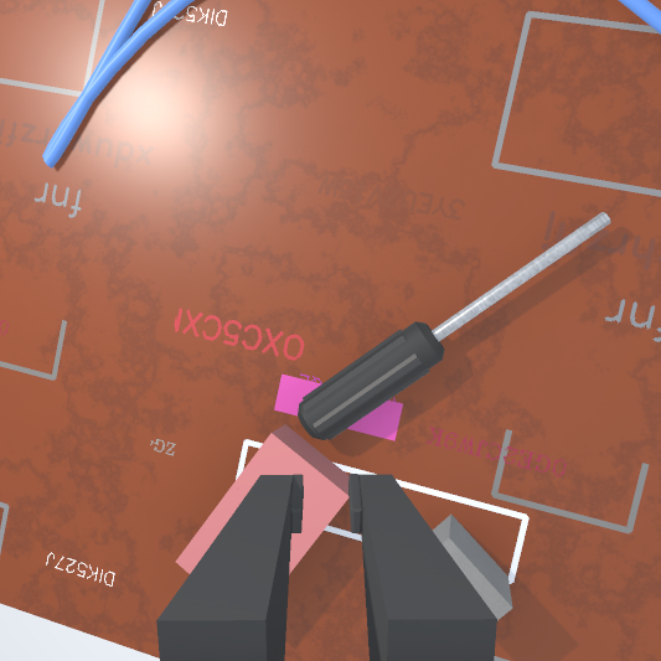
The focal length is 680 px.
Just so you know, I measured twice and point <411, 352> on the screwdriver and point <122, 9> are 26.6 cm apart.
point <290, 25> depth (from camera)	38.4 cm
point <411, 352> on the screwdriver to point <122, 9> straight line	26.6 cm
